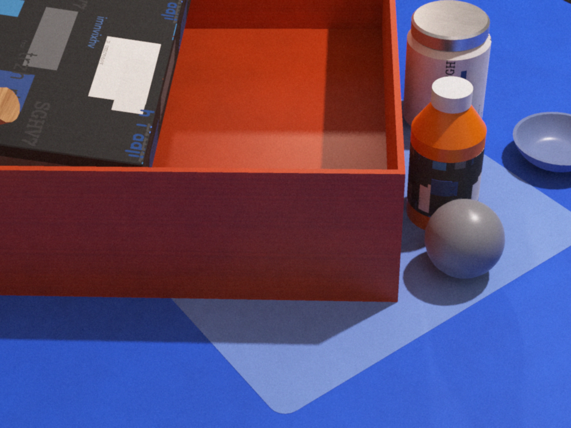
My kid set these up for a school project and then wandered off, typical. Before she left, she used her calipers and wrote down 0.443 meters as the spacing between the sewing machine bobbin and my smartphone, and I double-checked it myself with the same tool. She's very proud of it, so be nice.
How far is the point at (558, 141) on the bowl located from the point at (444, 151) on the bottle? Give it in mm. 182 millimetres
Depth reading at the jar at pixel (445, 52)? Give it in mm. 820 millimetres
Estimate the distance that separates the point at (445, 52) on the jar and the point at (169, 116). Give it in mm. 263 millimetres
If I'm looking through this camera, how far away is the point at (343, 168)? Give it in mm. 844 millimetres
